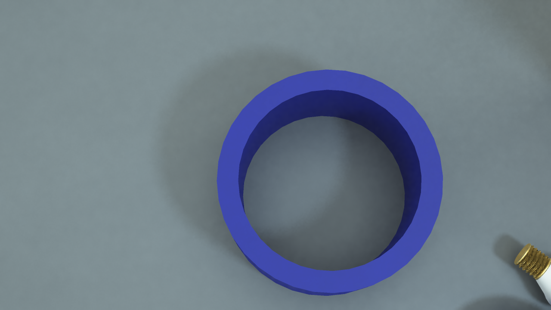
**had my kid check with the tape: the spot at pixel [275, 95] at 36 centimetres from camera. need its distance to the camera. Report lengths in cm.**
36 centimetres

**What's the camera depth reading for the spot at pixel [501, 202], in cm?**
39.9 centimetres

